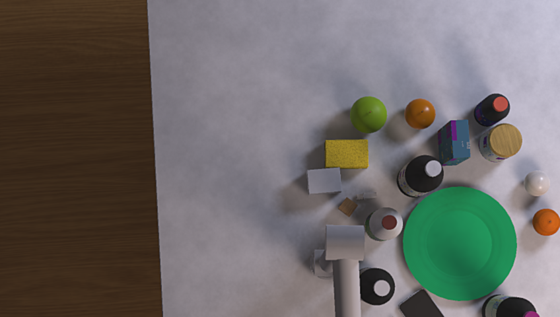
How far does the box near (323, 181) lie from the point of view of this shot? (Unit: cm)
Looks like 222 cm.
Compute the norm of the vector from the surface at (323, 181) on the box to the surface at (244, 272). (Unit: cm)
I get 27 cm.
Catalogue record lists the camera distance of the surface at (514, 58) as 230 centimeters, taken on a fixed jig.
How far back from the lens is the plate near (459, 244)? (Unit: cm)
The camera is 225 cm from the plate near (459, 244).
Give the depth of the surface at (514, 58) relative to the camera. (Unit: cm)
Using the given value, 230 cm.
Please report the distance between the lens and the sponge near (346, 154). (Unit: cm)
Depth: 224 cm.
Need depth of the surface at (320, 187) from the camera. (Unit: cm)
That's 222 cm.
